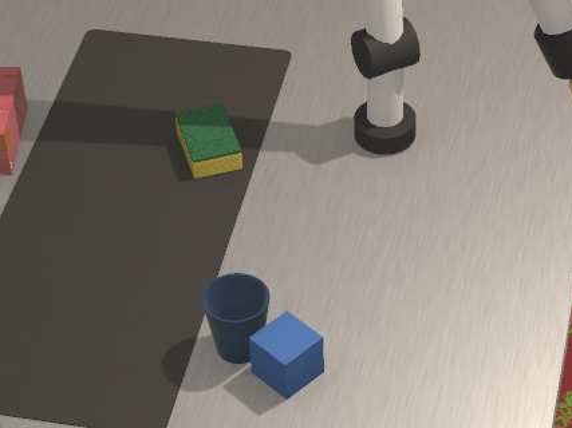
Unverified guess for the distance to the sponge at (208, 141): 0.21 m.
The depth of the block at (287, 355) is 1.94 m.
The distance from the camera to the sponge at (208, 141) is 2.21 m.
